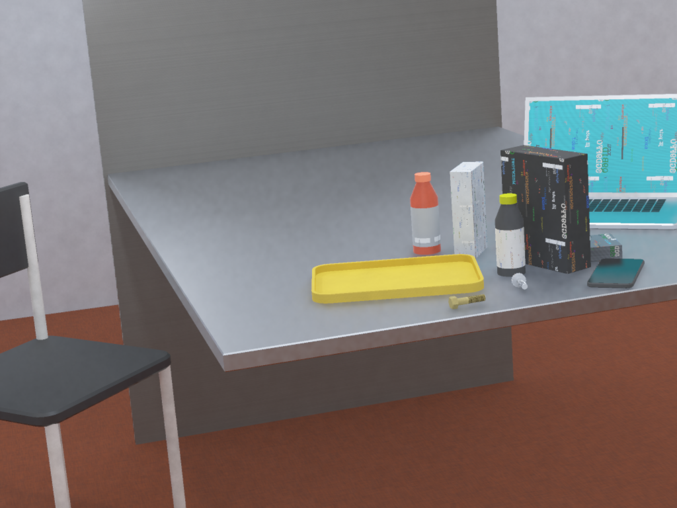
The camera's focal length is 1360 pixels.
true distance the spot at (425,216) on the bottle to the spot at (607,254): 1.2 feet.
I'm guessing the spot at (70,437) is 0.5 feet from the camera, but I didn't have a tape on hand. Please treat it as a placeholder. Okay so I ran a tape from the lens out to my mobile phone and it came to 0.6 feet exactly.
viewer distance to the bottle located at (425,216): 8.4 feet.
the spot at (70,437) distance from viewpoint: 13 feet.
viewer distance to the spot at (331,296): 7.6 feet.
